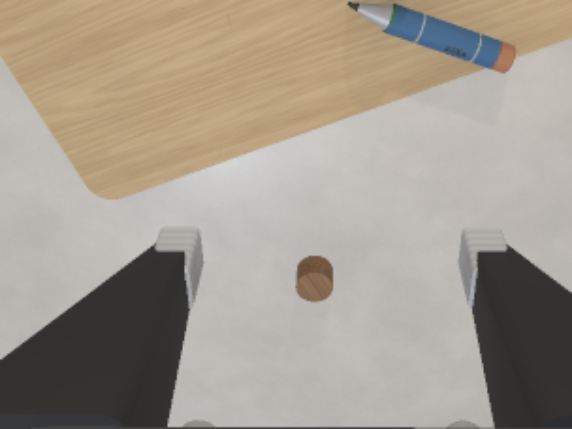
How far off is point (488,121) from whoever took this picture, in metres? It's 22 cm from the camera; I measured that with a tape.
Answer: 0.22
